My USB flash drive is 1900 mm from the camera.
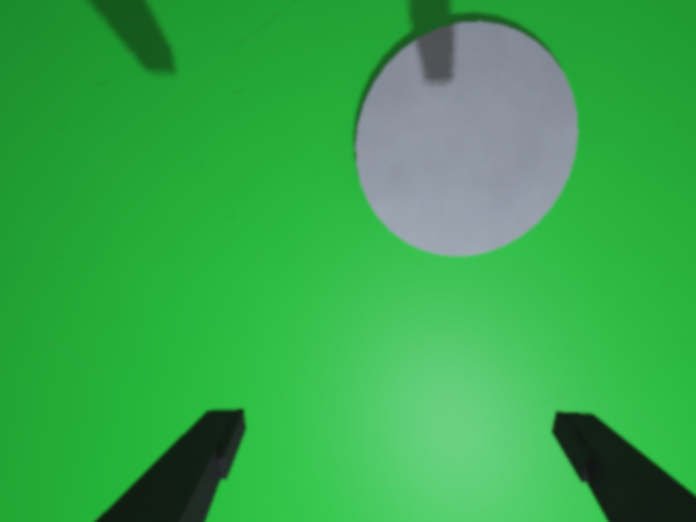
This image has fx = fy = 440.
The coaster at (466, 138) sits 191 mm from the camera.
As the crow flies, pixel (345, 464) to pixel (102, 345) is 147 mm.
